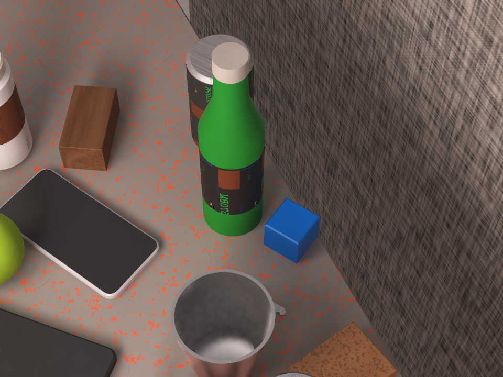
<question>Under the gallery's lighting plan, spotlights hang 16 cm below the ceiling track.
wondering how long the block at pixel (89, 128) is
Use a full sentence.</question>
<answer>The true length of the block at pixel (89, 128), not its pixel size, is 8.9 cm.</answer>
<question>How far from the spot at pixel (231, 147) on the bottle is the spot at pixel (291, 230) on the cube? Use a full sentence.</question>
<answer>The straight-line distance between the spot at pixel (291, 230) on the cube and the spot at pixel (231, 147) on the bottle is 12.1 cm.</answer>
